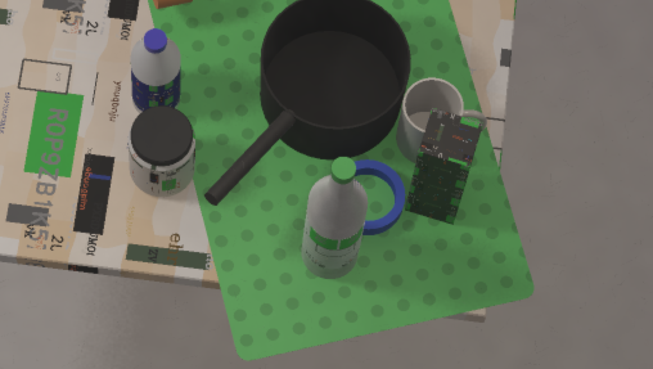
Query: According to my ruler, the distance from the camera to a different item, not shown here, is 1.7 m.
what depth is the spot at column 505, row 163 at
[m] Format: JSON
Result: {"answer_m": 4.19}
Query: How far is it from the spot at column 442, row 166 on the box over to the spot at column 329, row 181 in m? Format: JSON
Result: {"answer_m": 0.18}
